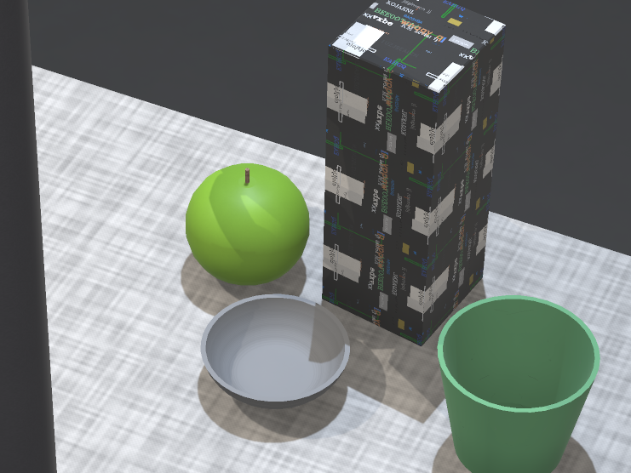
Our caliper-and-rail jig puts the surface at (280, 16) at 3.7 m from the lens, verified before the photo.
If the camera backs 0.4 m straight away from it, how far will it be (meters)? 4.1 m
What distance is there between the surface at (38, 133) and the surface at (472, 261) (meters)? 0.42 m
